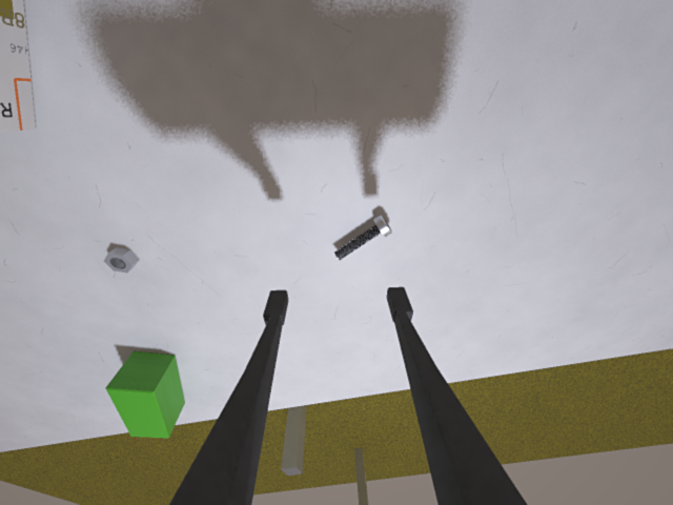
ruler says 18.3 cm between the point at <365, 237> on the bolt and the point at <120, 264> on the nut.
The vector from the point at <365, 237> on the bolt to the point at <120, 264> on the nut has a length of 18.3 cm.
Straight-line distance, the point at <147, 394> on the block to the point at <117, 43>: 25.6 cm.
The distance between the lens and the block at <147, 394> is 21.3 cm.
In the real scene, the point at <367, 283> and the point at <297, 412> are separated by 216.1 cm, point to point.
